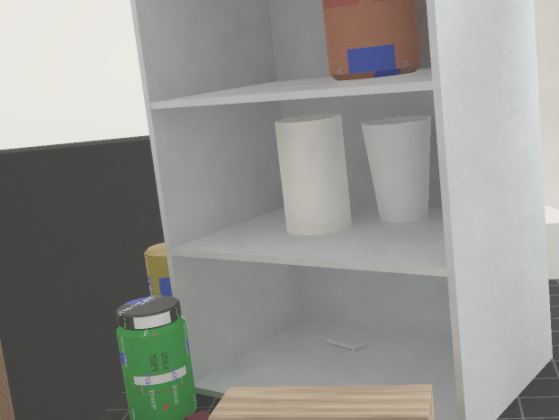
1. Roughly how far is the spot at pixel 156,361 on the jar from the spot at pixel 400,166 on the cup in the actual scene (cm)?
29.9 cm
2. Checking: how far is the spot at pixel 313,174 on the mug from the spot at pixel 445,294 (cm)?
Around 21.2 cm, point to point.
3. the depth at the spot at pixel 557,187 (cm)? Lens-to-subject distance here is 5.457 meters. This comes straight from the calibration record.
It's 545.7 cm away.
